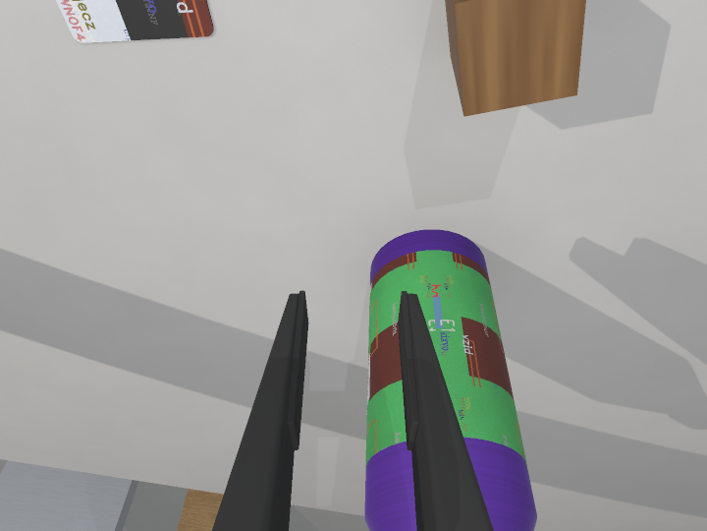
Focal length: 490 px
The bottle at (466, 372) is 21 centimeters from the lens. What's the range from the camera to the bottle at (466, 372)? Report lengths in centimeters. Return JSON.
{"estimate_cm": 21}

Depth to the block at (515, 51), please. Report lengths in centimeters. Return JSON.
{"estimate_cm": 15.3}

